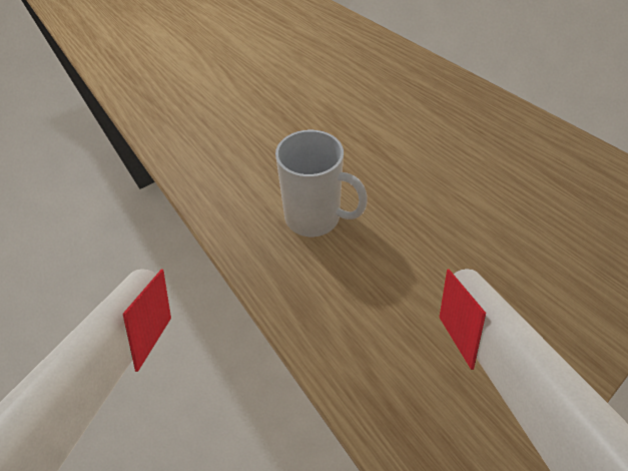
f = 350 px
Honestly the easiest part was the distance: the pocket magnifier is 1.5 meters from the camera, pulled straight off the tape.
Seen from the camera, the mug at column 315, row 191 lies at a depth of 0.39 meters.
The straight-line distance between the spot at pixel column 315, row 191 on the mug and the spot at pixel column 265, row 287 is 0.13 meters.
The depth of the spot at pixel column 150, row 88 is 0.67 meters.
